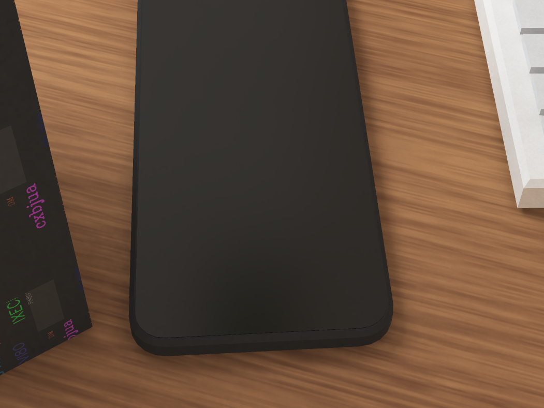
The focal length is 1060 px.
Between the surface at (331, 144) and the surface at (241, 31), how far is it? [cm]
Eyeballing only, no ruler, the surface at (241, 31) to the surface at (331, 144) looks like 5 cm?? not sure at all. 6
